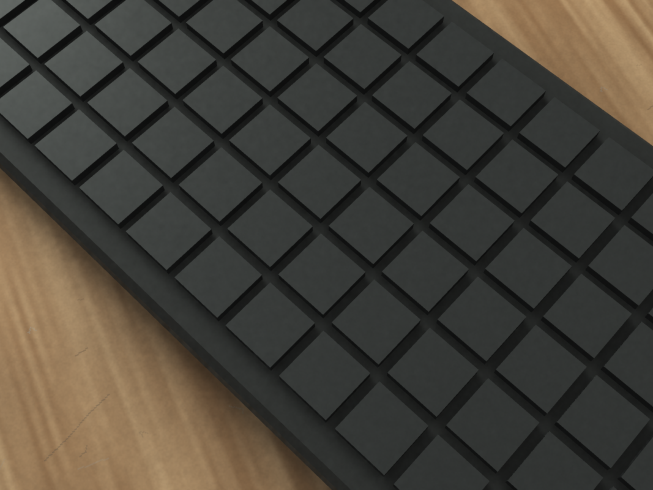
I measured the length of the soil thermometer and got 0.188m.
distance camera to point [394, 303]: 0.224m
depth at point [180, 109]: 0.251m
